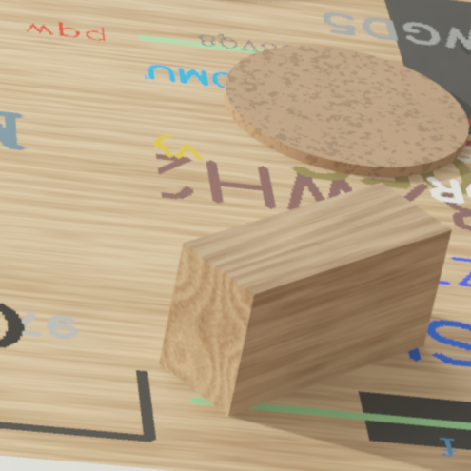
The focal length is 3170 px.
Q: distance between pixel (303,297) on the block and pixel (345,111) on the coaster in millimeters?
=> 186
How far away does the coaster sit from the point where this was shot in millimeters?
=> 1096
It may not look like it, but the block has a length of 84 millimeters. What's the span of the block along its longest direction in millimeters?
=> 84
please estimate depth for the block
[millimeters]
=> 847
